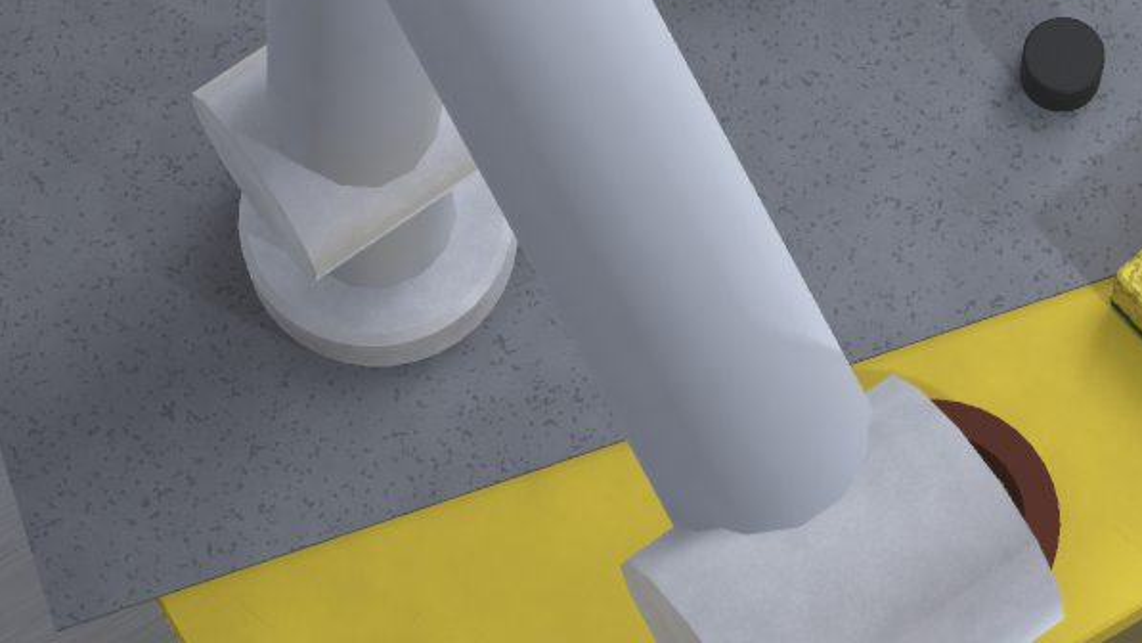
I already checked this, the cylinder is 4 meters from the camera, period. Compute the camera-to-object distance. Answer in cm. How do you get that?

Distance = 400.0 cm (given)
So the depth is 400.0 cm.
